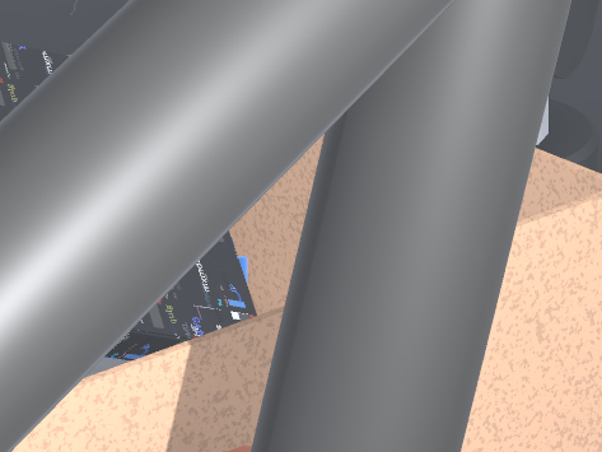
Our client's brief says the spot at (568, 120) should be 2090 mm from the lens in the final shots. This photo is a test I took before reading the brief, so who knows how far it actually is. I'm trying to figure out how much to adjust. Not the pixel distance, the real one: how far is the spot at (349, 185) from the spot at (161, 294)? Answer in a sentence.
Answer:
Measured point to point, the spot at (349, 185) and the spot at (161, 294) are 156 mm apart.
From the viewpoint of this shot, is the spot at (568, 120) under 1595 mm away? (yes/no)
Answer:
No.
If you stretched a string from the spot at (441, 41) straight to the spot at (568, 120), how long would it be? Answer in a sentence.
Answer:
A string stretched from the spot at (441, 41) to the spot at (568, 120) would measure 705 mm.
